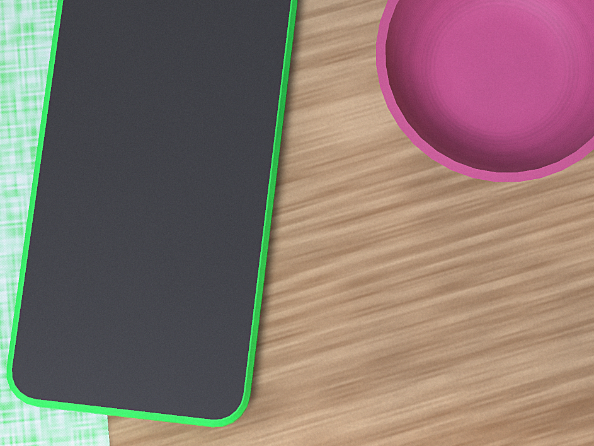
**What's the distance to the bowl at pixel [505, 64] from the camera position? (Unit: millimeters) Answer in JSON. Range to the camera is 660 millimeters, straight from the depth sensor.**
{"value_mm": 660}

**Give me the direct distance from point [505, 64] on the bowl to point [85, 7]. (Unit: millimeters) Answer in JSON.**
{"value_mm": 135}

